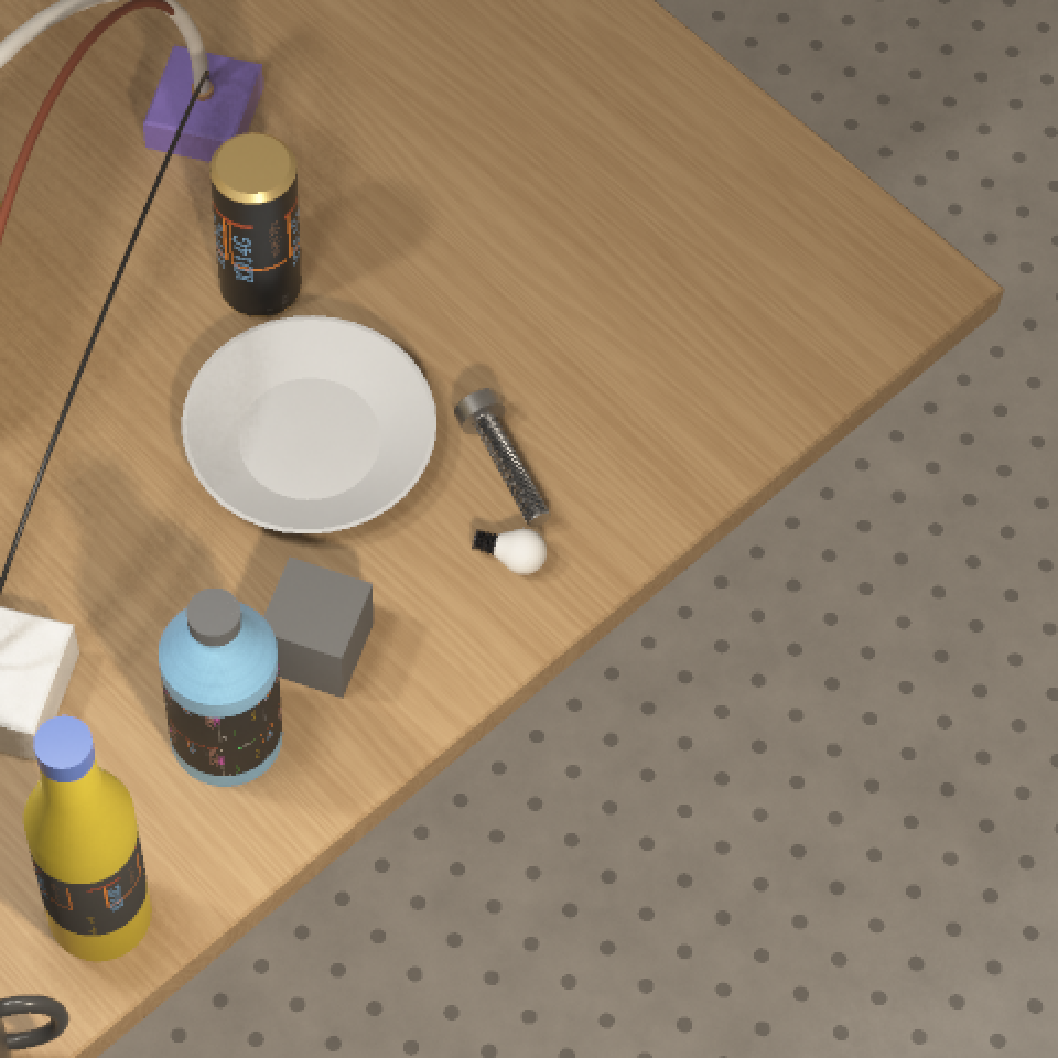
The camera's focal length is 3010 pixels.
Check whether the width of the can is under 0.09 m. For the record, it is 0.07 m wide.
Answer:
Yes
